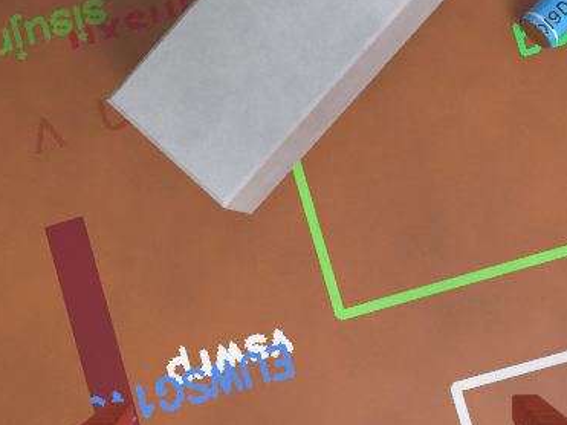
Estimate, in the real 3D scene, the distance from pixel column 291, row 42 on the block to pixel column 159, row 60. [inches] roughly 1.5 inches
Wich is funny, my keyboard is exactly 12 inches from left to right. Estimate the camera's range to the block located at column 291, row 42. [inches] roughly 8.1 inches
